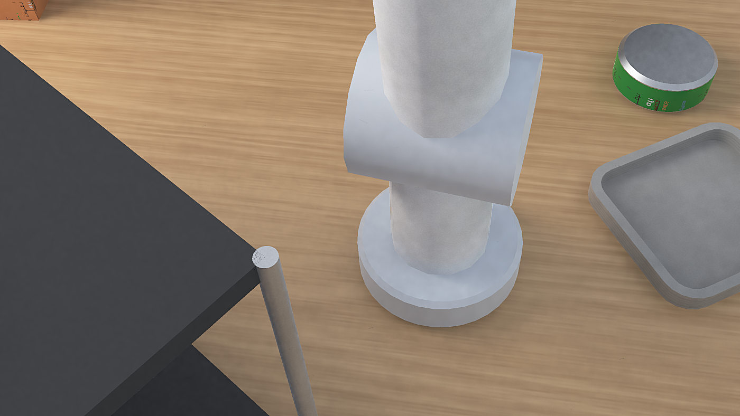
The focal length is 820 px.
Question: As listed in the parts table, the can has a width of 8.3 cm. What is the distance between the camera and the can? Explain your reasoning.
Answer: Actual span ≈ 8.3 cm (given)
Endpoints: (617, 52), (711, 83)
Apparent span = √((711 − 617)² + (83 − 52)²) = 99 px
Depth = focal length × actual span ÷ apparent span = 820 × 8.3 ÷ 99 = 68.7 cm
